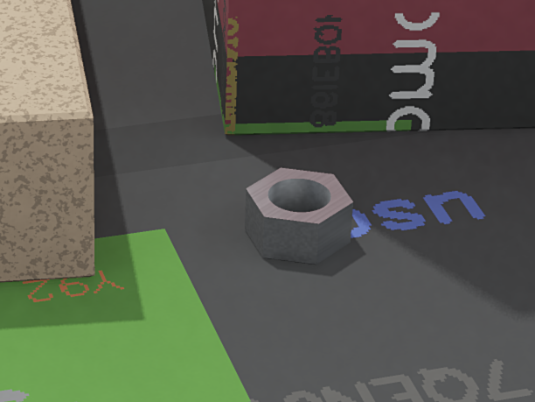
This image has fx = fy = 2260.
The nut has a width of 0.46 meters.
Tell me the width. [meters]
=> Roughly 0.018 meters. The 0.46 meters figure must have the wrong number or unit.
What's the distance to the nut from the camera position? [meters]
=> 0.38 meters
